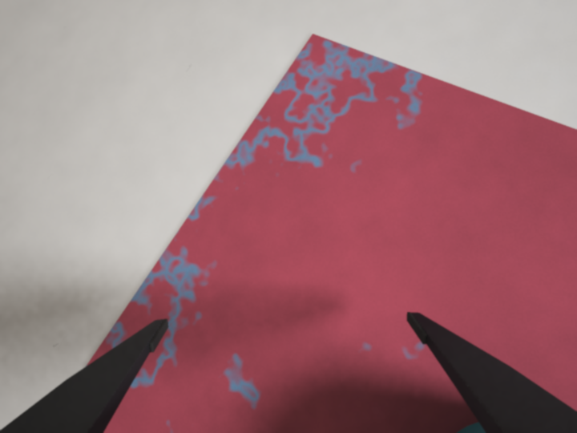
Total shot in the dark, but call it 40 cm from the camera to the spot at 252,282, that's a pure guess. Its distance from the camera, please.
20 cm

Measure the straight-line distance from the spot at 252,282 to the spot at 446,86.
15 cm

